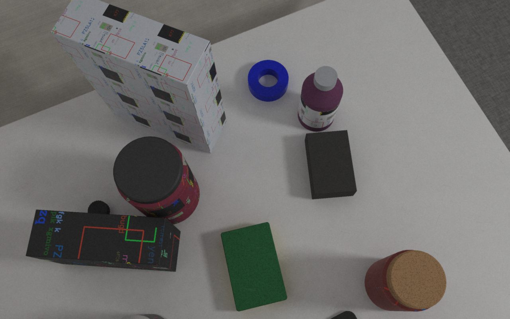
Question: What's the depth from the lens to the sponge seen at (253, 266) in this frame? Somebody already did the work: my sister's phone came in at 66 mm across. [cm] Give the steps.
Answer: True span: about 6.8 cm
Edge pixels: (228, 272), (278, 260)
Span in pixels = sqrt((278 - 228)^2 + (272 - 260)^2) = 51 px
Focal length: about 450 px
Depth = focal length * true span / span in pixels = 450 * 6.8 / 51 = 60.0 cm
